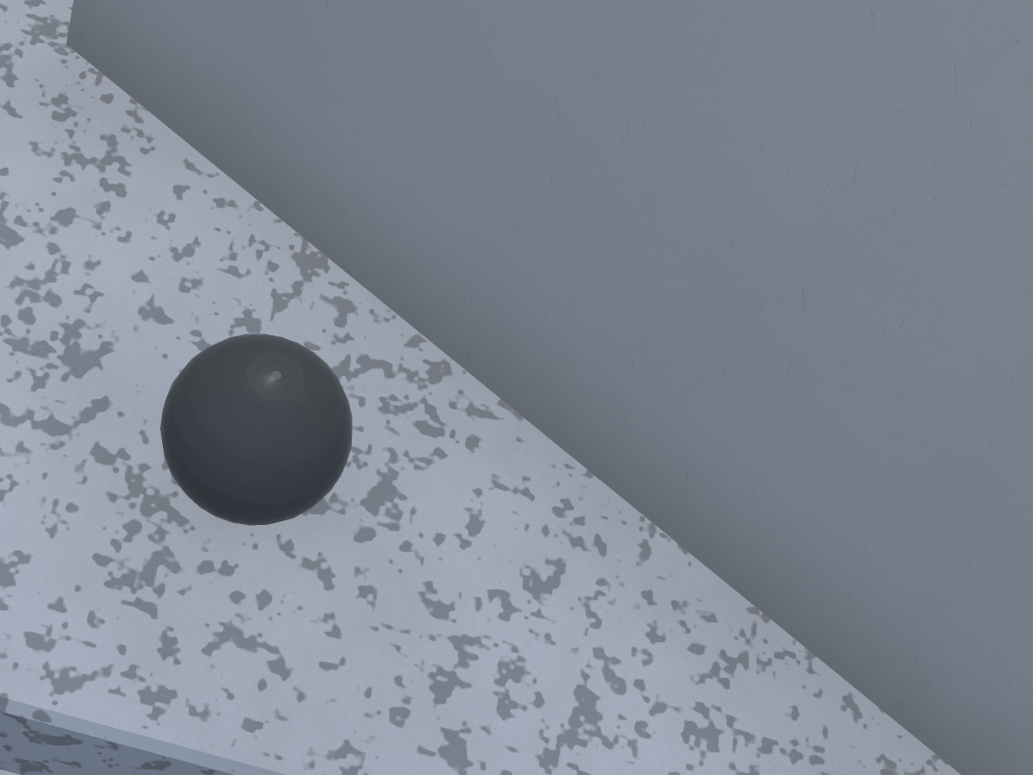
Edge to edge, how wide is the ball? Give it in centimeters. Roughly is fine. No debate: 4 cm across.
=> 4
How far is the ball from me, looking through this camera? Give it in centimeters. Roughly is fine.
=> 40
